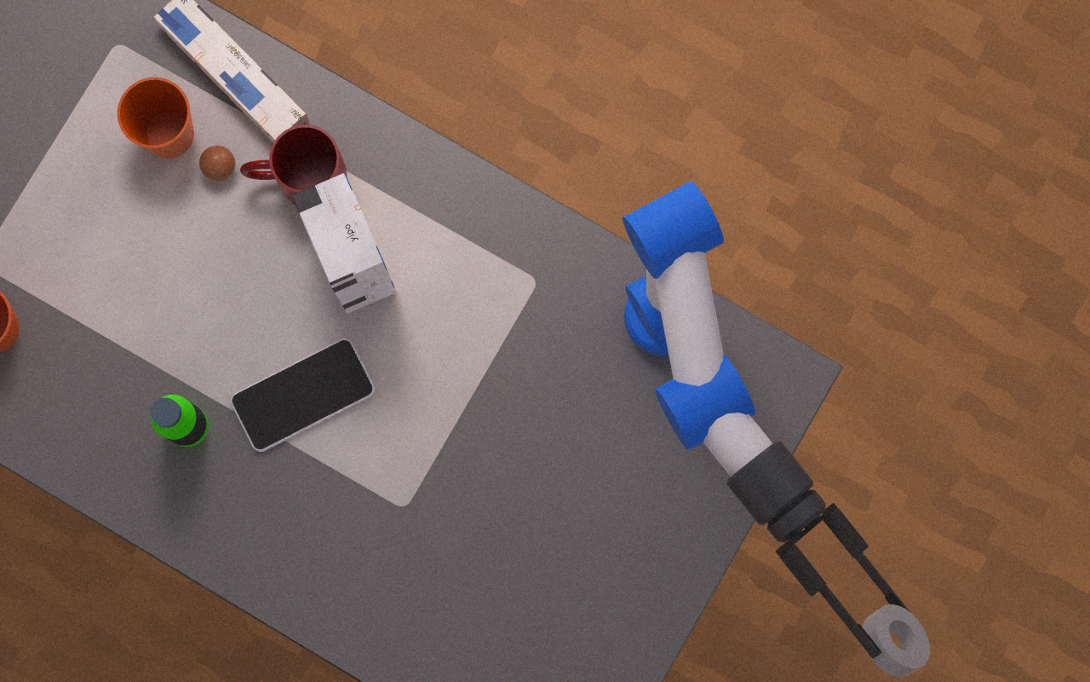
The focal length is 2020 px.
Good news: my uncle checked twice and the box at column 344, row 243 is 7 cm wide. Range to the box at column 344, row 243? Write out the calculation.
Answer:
Actual size = 7.0 cm (your figure)
Endpoints: (318, 255), (370, 232)
Size in pixels = √((370 − 318)² + (255 − 232)²) = 57 px
Distance = focal length × actual size / size in pixels = 2020 × 7.0 / 57 = 248.1 cm
